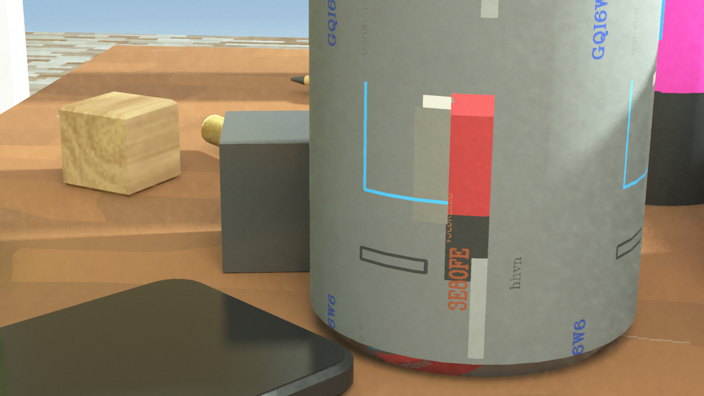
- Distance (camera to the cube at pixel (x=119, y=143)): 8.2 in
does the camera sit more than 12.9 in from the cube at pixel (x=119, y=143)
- No.
